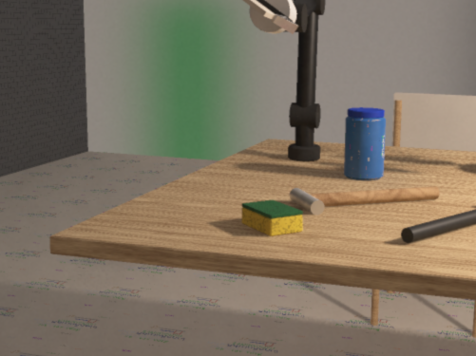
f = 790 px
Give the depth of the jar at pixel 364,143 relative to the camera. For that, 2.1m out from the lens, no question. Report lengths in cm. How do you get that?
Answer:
Distance from the camera = 210.0 cm (your figure)
No estimate is needed, so the answer is 210.0 cm.
